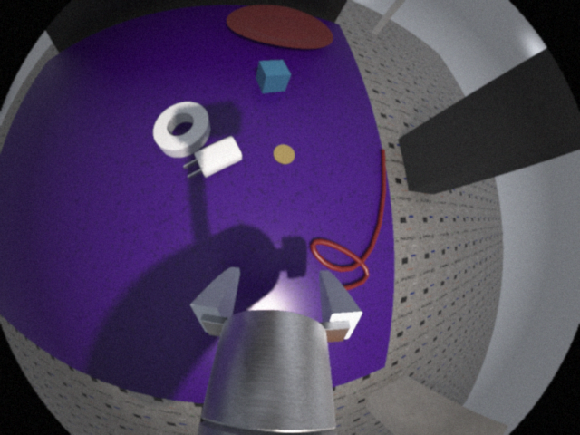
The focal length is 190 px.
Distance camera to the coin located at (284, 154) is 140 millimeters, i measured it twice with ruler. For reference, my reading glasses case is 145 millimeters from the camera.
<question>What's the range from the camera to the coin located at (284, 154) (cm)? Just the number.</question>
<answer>14</answer>
